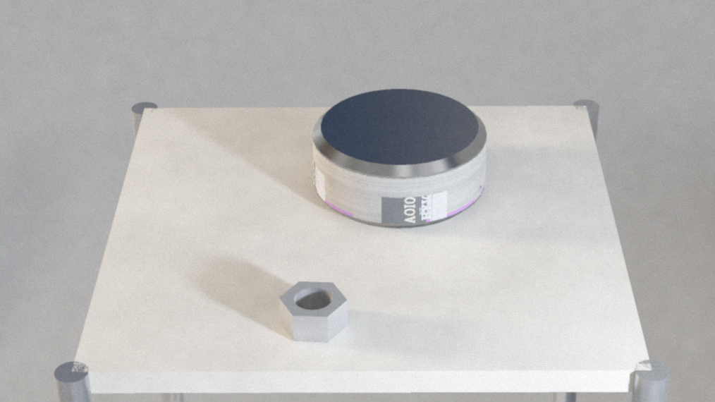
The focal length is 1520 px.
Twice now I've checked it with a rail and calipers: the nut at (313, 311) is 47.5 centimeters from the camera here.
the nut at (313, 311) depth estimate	47.5 centimeters
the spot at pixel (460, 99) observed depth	301.2 centimeters
